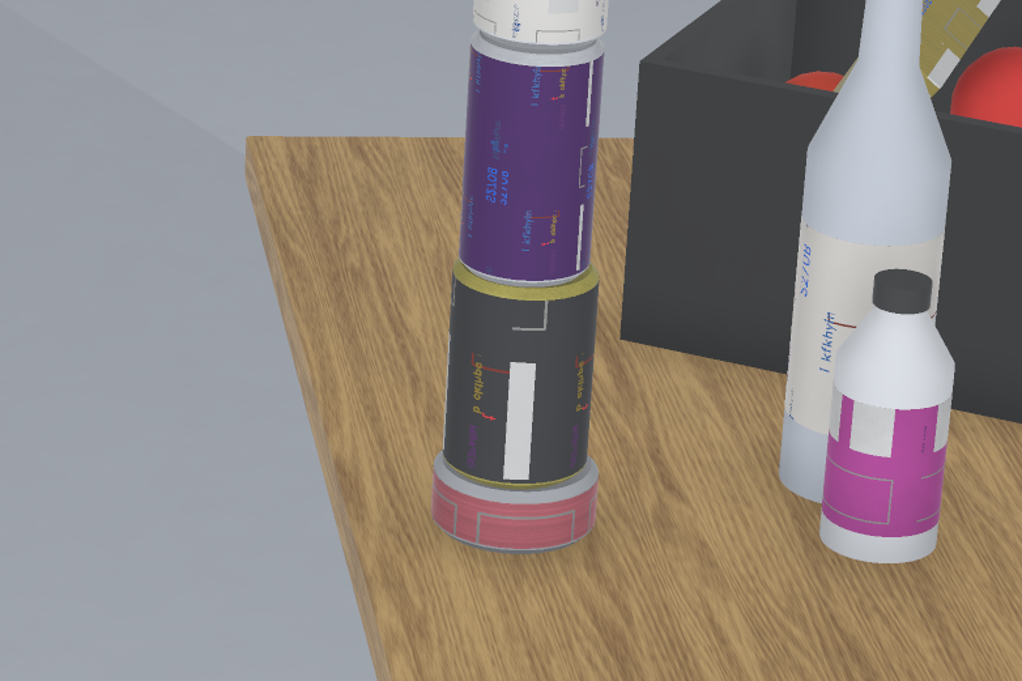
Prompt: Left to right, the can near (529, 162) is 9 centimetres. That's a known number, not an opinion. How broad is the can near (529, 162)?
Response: 9 centimetres

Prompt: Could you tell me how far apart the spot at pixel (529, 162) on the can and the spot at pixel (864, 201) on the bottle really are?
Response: 27 centimetres

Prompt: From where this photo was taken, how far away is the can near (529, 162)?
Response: 270 centimetres

